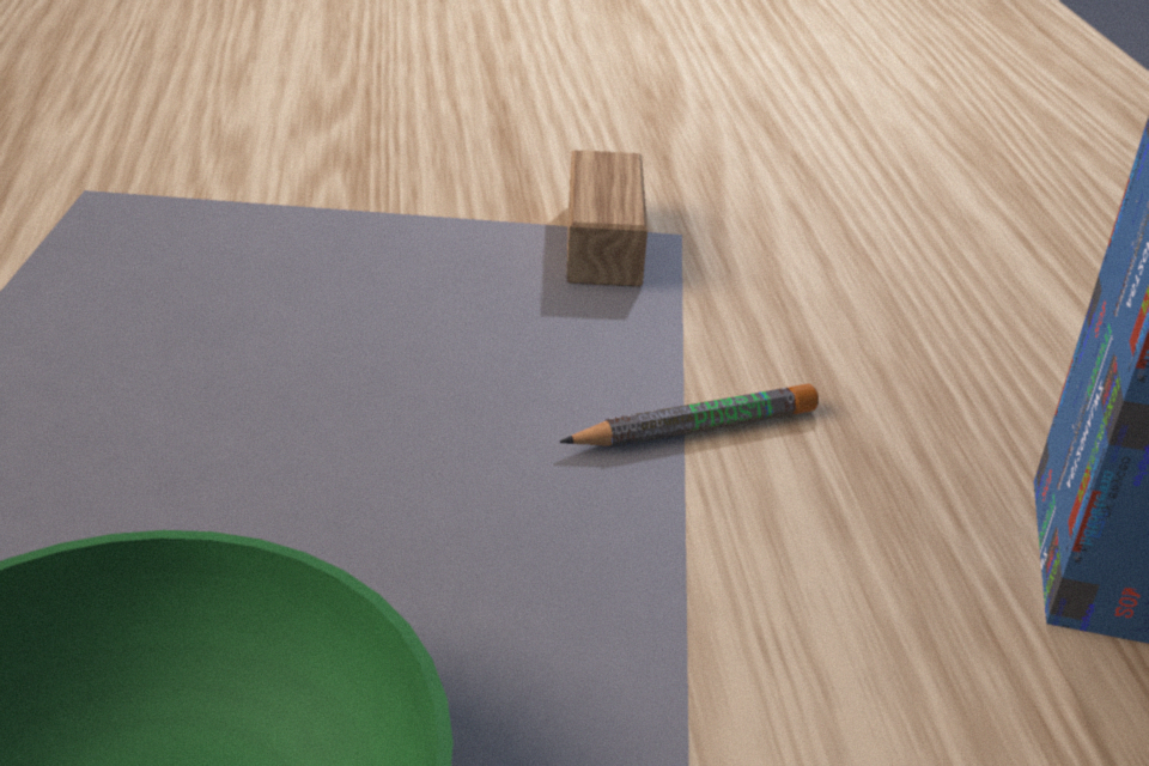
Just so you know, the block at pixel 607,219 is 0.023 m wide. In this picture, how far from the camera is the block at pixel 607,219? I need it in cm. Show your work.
Physical size: about 2.3 cm (your figure)
Edges: (569, 217), (647, 219)
Apparent size = sqrt((647 - 569)^2 + (219 - 217)^2) = 78 px
Focal length: about 1330 px
Distance from the camera = focal length * physical size / apparent size = 1330 * 2.3 / 78 = 39.2 cm
